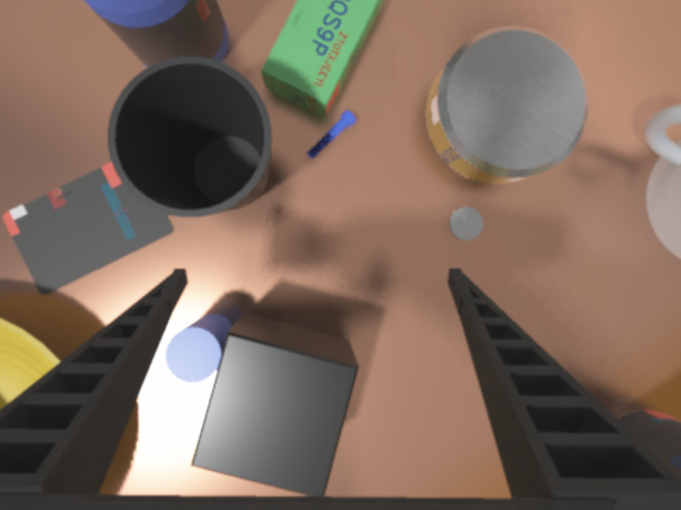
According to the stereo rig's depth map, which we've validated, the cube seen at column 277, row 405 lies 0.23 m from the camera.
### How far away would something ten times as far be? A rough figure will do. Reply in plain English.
Going by the figure you gave, it's 2.3 m.

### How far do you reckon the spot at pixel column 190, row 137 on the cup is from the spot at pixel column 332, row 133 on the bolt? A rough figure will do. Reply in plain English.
It comes to 0.08 m.

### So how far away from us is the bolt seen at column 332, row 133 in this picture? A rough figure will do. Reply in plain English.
0.29 m.

